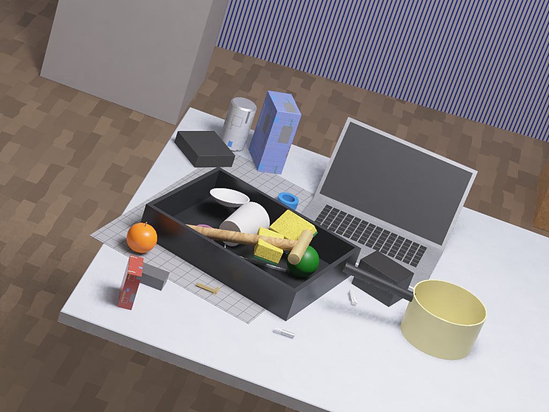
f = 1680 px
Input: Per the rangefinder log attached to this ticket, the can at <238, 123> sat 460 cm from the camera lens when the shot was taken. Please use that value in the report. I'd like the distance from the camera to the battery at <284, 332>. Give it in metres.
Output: 3.93 m.
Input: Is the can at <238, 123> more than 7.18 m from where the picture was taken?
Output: No.
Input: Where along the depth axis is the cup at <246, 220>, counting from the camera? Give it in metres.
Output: 4.17 m.
